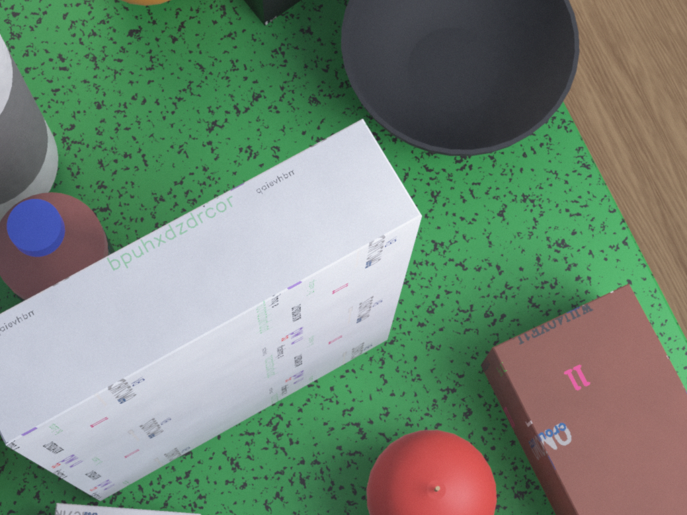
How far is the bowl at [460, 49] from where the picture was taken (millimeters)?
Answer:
995 mm
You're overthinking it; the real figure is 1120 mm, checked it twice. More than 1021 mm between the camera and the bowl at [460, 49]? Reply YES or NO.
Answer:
YES
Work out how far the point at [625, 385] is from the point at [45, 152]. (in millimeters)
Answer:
440 mm
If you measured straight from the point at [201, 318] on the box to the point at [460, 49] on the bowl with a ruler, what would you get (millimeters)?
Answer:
465 mm
